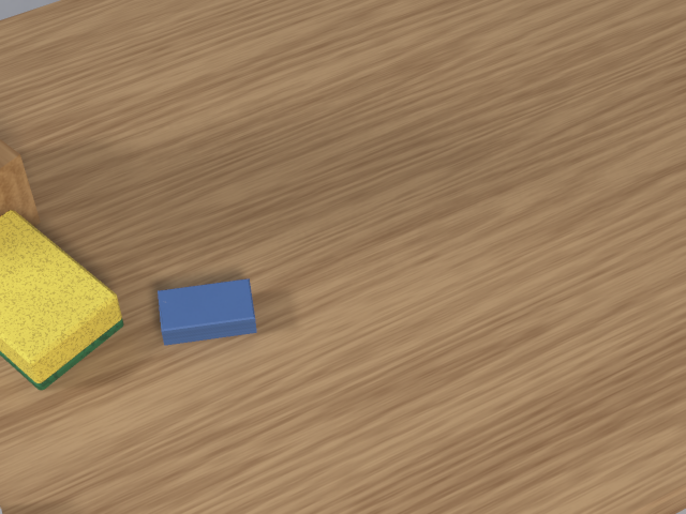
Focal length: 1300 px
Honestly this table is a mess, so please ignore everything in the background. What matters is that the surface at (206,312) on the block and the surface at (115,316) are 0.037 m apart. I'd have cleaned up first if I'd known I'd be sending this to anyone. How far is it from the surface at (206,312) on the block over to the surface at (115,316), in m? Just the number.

0.037

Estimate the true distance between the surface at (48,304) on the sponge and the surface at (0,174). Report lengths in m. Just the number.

0.06

